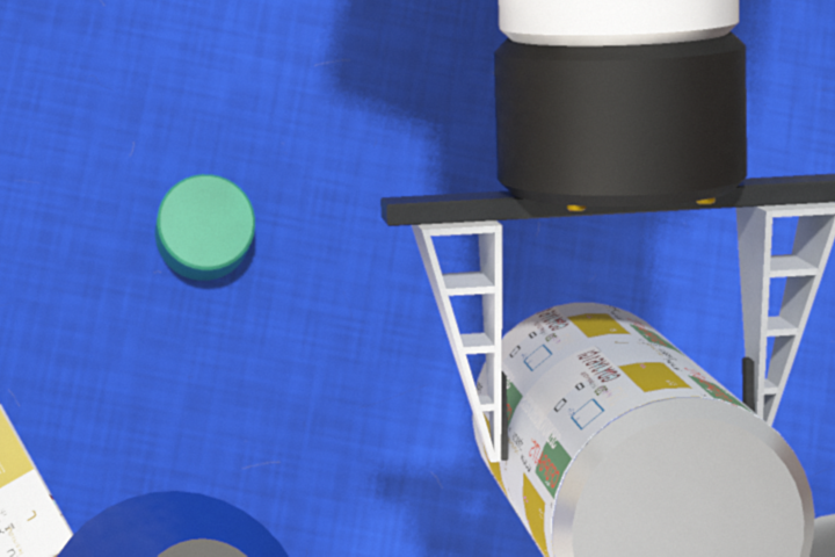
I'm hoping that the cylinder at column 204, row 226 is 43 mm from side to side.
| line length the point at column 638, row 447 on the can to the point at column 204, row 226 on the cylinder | 288 mm |
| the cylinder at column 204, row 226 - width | 36 mm |
